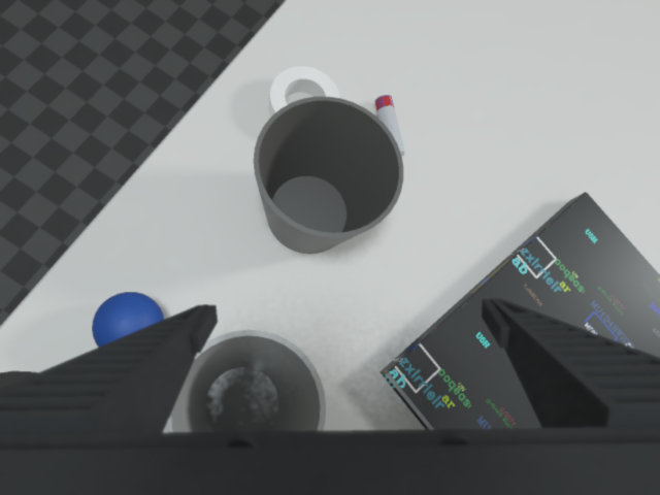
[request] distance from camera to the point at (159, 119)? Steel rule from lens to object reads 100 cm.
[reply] The camera is 100 cm from the point at (159, 119).
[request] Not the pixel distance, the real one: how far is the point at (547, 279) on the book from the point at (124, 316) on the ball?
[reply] I get 29.2 cm.
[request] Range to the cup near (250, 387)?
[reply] The depth is 33.6 cm.
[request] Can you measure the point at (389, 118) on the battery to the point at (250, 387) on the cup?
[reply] It comes to 22.4 cm.
